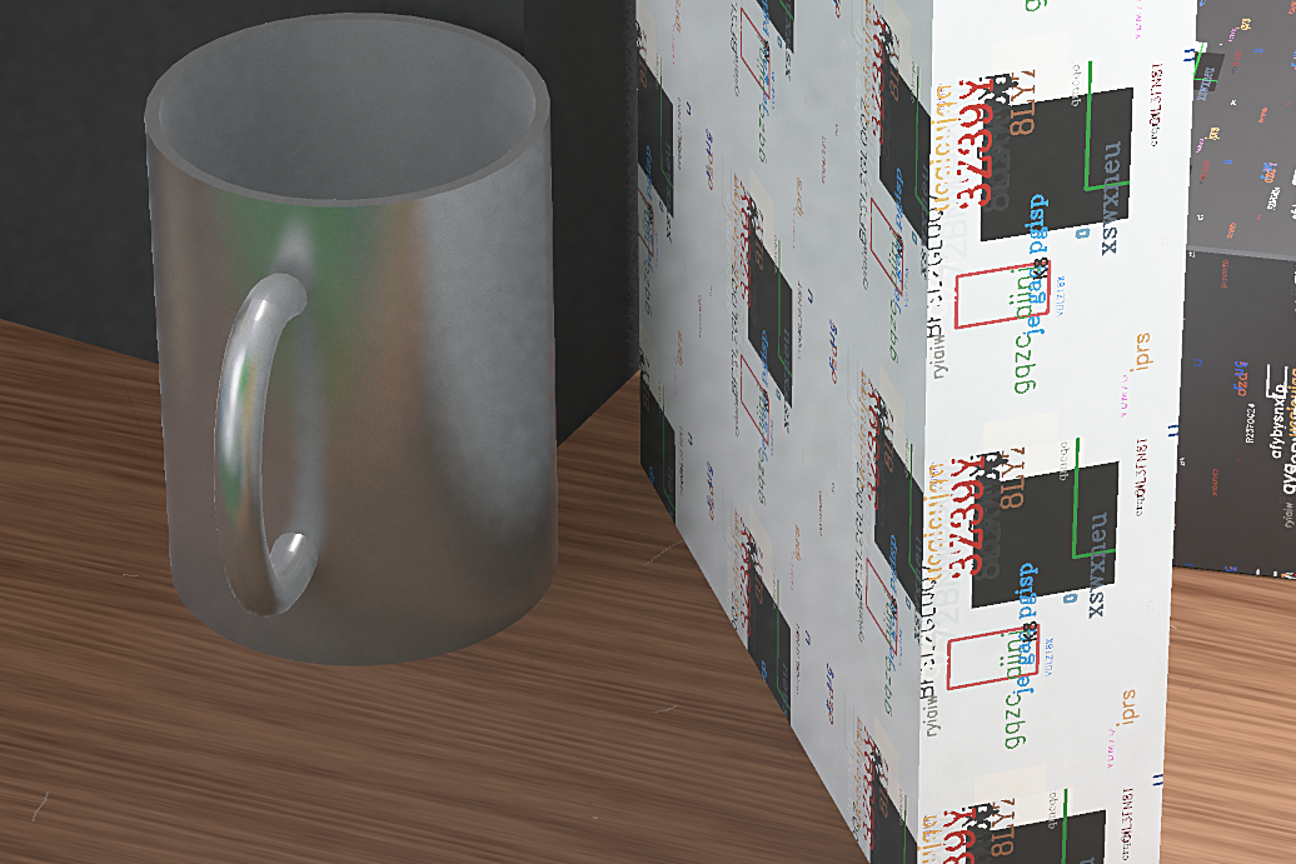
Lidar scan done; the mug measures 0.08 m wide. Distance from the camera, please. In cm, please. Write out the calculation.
Physical size = 8.0 cm (from the question)
Edge pixels: (158, 344), (553, 334)
Size in pixels = √((553 - 158)² + (344 - 334)²) = 395 px
Focal length ≈ 6100 px
Distance = focal length × physical size / size in pixels = 6100 × 8.0 / 395 = 123.5 cm
